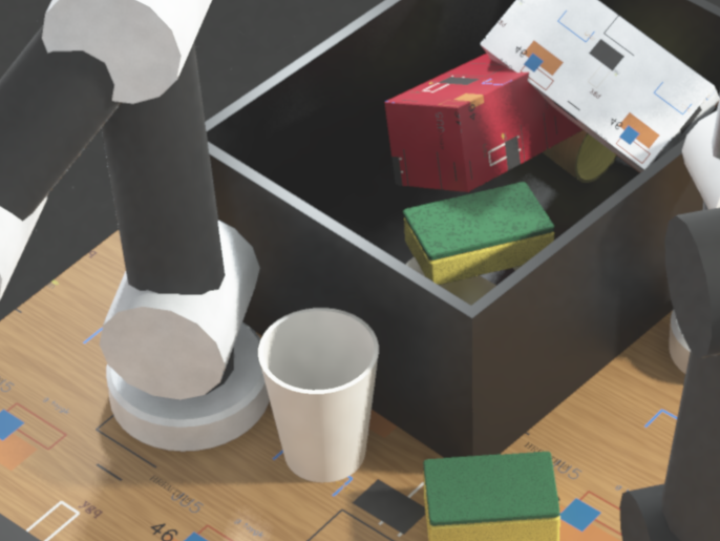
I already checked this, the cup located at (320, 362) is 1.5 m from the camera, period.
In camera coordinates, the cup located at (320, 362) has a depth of 1.5 m.
